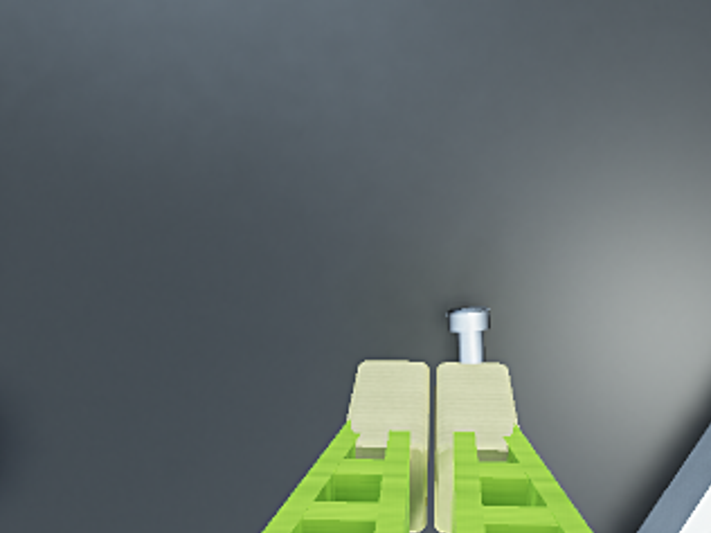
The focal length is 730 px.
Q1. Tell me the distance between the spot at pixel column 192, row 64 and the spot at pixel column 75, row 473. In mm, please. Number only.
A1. 161

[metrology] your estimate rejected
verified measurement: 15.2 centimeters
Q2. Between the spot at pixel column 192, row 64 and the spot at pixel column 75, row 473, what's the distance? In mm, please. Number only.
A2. 152

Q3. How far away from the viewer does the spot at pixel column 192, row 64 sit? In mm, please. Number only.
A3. 271

